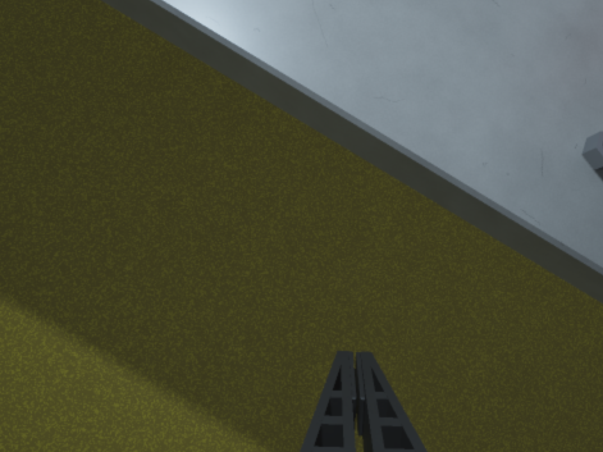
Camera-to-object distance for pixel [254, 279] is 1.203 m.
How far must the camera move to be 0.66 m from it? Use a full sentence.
That comes to 0.543 m.
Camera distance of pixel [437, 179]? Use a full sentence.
The distance between the lens and pixel [437, 179] is 0.21 m.
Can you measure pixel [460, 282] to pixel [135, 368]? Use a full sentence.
The Euclidean distance from pixel [460, 282] to pixel [135, 368] measures 1.011 m.
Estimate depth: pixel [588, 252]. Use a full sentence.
Pixel [588, 252] has a depth from the camera of 0.202 m.
